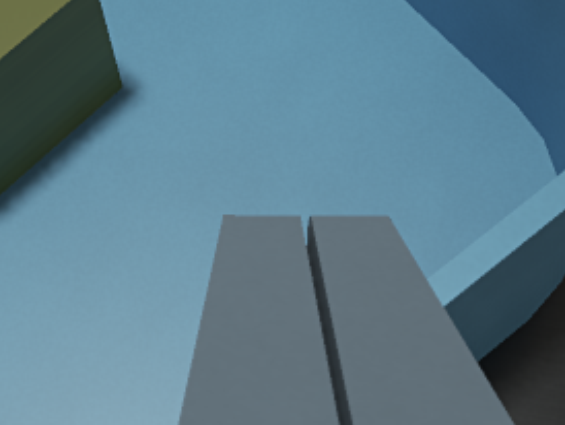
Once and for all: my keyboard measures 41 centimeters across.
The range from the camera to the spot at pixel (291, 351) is 8.7 centimeters.
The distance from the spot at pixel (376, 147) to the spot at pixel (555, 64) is 3.4 centimeters.
